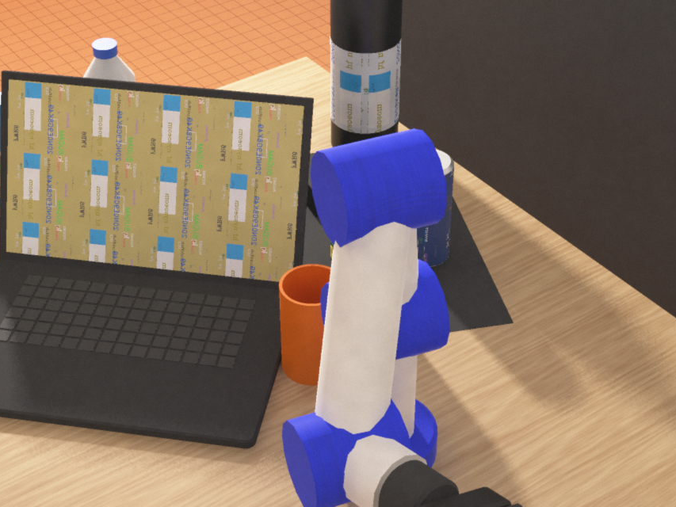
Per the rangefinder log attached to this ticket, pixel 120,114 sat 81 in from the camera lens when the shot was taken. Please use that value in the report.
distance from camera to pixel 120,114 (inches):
81
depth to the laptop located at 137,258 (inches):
82.9
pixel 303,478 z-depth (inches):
63
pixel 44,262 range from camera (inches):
83.9
